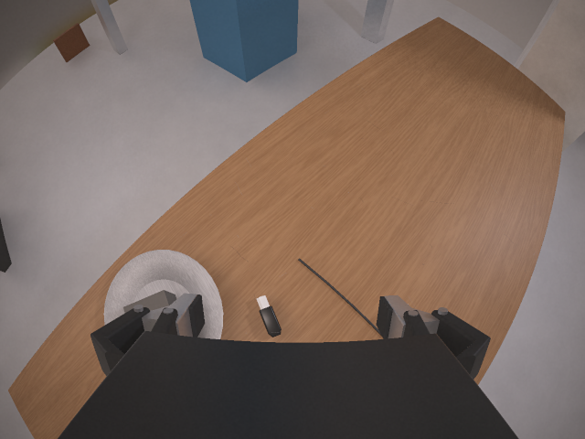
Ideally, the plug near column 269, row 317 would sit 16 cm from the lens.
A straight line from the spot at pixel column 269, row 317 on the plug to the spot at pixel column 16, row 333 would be 194.8 cm long.
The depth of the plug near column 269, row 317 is 32 cm.
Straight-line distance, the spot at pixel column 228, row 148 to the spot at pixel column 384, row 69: 117.9 cm.
